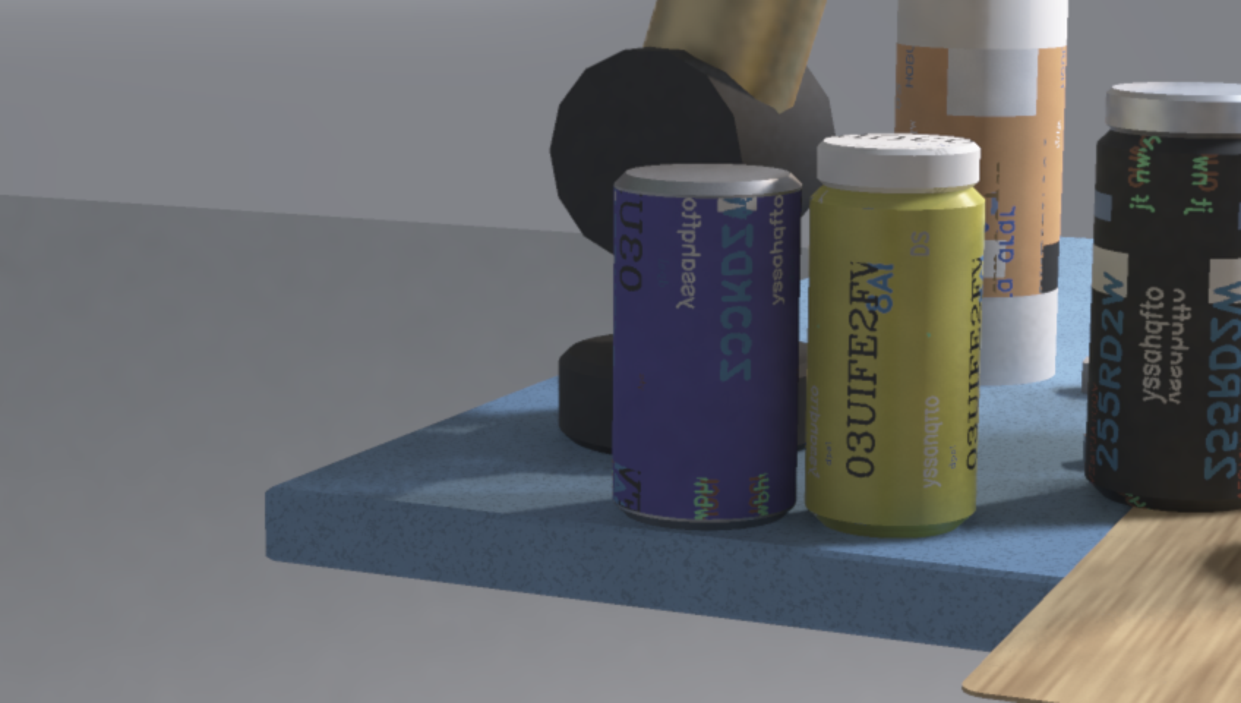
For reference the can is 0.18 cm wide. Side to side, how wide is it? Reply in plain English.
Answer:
Roughly 6.4 cm. The 0.18 cm figure must have the wrong number or unit.
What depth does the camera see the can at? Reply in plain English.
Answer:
I'd say 91.5 cm.
